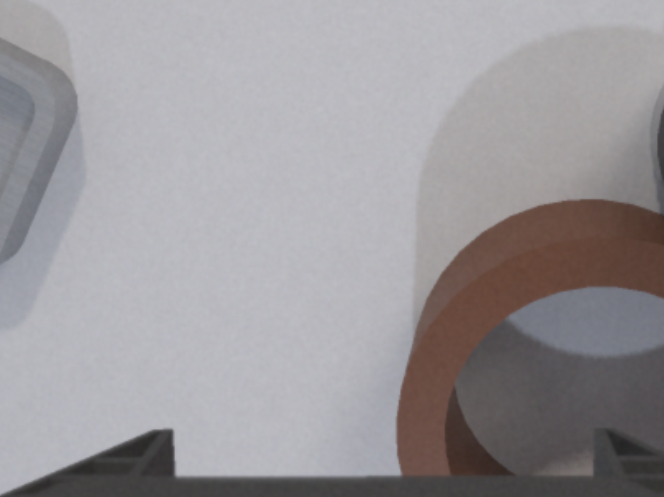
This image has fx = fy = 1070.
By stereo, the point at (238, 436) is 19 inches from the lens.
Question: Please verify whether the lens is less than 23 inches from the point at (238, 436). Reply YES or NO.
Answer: YES

